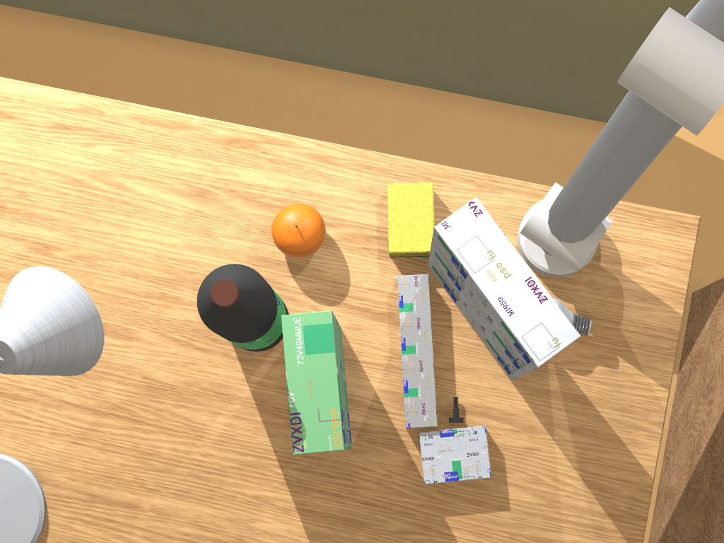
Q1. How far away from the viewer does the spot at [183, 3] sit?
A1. 221cm

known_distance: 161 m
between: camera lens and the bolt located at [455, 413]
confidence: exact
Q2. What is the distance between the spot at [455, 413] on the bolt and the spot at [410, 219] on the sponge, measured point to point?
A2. 27cm

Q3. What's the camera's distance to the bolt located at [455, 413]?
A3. About 161cm, going by the photo. Is 161 m a typo?

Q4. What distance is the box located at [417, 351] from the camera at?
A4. 160cm

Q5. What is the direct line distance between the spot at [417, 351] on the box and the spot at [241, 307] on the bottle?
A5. 32cm

